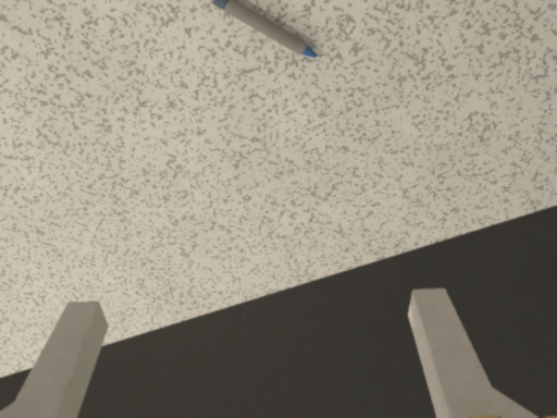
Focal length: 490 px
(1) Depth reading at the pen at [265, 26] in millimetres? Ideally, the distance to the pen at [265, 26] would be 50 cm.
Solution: I'd say 339 millimeters.
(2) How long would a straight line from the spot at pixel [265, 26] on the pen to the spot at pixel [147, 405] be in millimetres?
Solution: approx 2053 millimeters
